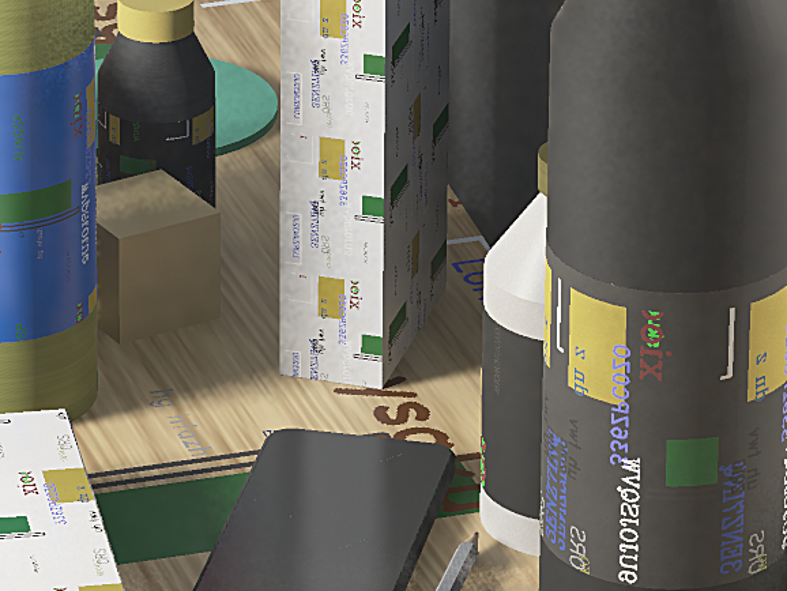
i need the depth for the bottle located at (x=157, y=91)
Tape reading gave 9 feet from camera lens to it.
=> It's 9 feet, as stated.
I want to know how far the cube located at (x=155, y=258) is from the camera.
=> 9 feet.
